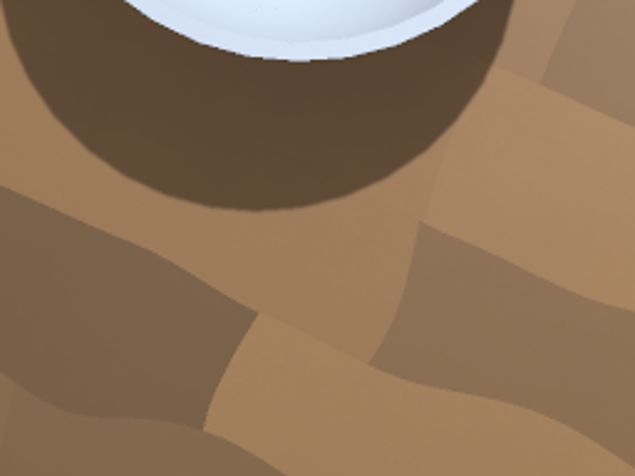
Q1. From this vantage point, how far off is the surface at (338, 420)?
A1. Measured from the camera, the surface at (338, 420) is 23.5 cm away.

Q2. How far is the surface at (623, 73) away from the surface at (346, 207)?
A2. Straight-line distance, the surface at (623, 73) to the surface at (346, 207): 5.7 cm.

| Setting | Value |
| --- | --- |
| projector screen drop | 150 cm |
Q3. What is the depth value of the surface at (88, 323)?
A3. The surface at (88, 323) is at a depth of 23.9 cm.

